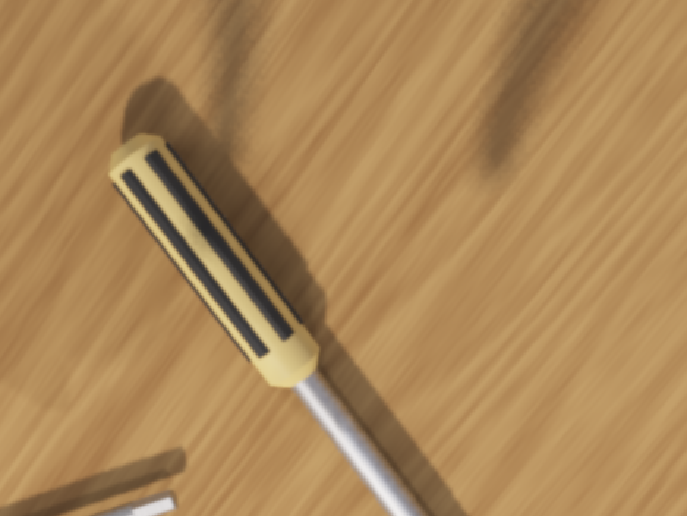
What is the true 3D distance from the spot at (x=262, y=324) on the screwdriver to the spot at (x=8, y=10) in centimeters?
9.1 centimeters.
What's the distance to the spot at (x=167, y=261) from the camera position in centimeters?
23.3 centimeters.
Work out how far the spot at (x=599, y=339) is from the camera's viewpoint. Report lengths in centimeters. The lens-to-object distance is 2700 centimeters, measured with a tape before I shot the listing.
It looks closer to 23.4 centimeters, so I'd double-check that 2700 centimeters.
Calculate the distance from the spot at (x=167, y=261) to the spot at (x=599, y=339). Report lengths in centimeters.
10.2 centimeters.
